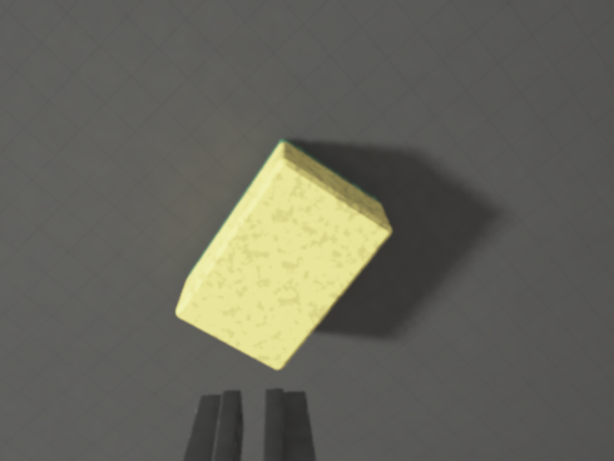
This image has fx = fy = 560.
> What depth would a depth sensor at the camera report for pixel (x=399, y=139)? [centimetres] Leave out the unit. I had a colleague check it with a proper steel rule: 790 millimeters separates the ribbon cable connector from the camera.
25.8
